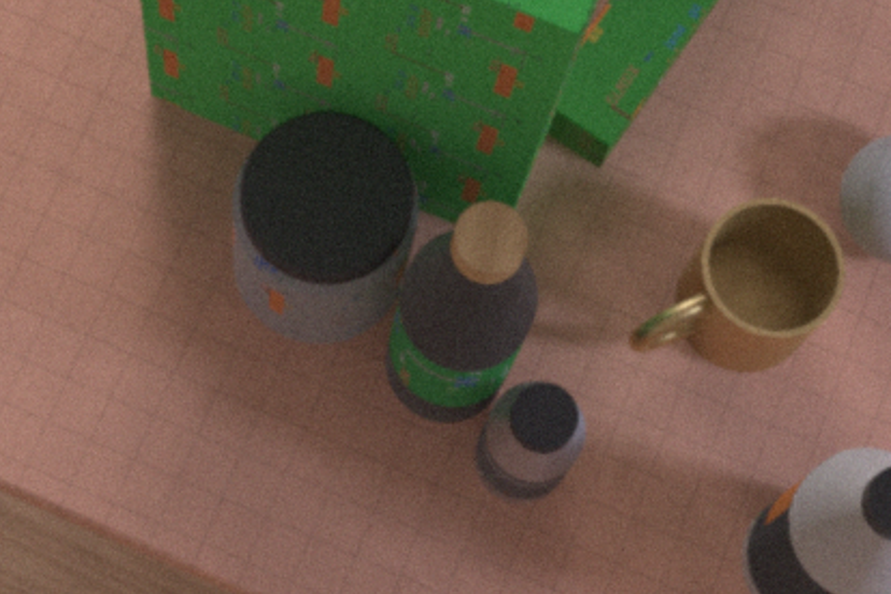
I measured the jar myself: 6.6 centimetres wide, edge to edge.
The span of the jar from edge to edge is 6.6 centimetres.
